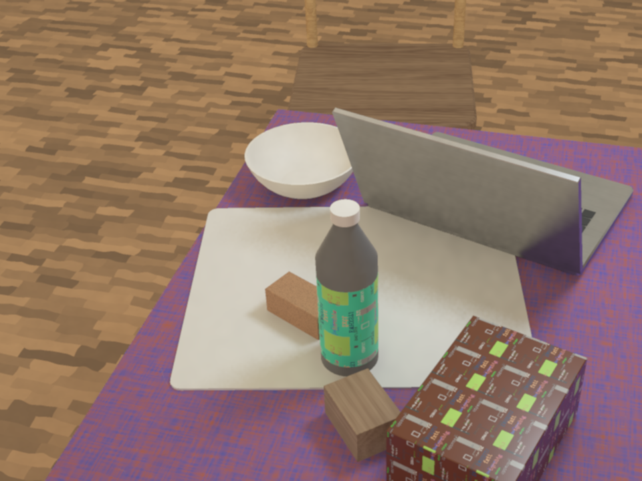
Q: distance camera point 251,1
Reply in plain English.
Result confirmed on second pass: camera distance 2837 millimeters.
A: The depth is 2837 millimeters.
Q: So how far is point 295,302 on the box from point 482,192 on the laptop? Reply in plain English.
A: Straight line: 195 millimeters.
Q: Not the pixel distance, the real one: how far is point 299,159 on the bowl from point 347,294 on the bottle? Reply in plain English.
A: It comes to 346 millimeters.
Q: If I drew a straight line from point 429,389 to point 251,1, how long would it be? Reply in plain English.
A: 2343 millimeters
